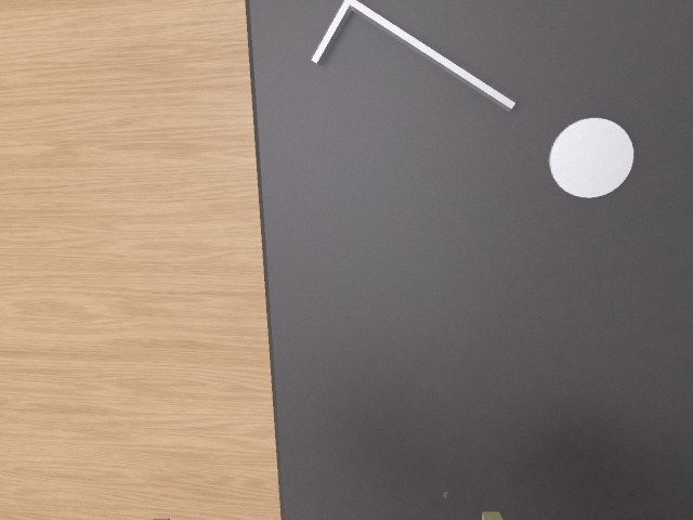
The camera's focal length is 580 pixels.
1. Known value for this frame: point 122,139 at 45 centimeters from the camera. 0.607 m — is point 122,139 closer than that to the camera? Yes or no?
yes
